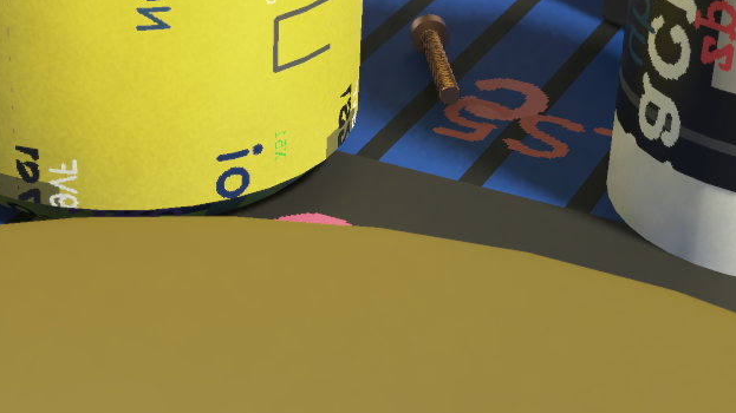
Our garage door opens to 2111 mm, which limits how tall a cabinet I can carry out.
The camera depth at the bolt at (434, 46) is 359 mm.
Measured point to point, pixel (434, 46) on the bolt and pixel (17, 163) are 97 mm apart.
